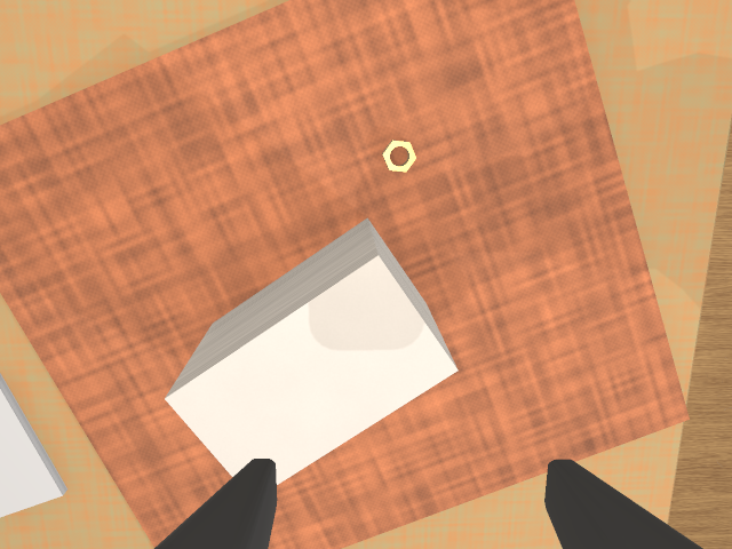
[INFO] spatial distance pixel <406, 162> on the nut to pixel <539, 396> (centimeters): 13.6
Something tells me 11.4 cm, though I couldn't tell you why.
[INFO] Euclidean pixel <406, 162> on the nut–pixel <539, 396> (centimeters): 13.6
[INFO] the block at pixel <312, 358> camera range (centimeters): 19.4
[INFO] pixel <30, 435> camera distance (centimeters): 27.9
